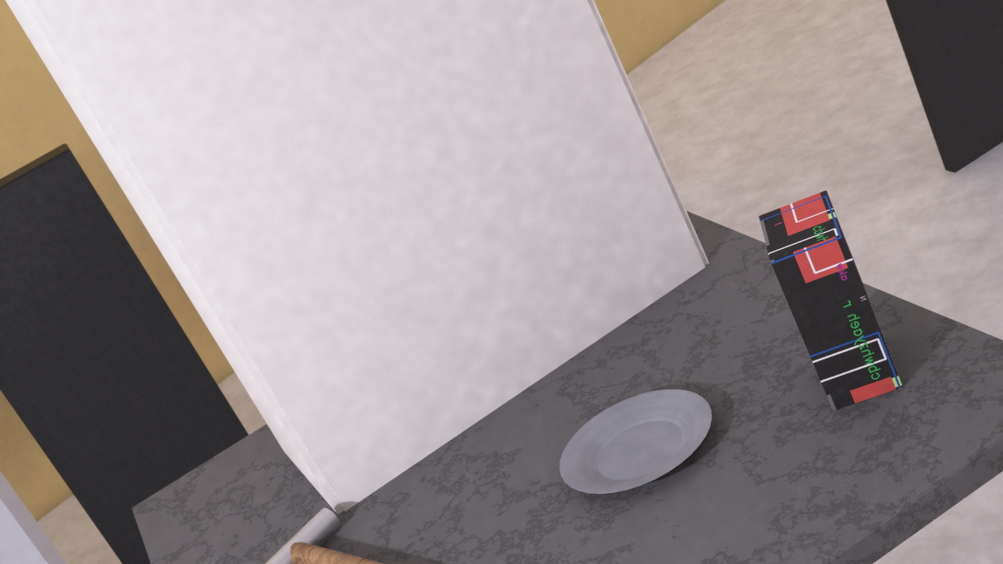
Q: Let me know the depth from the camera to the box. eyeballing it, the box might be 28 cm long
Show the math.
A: True size ~ 18.8 cm
Edges: (790, 204), (866, 399)
Apparent size = sqrt((866 - 790)**2 + (399 - 204)**2) = 209 px
Focal length ~ 1440 px
Depth = focal length * true size / apparent size = 1440 * 18.8 / 209 = 129.5 cm
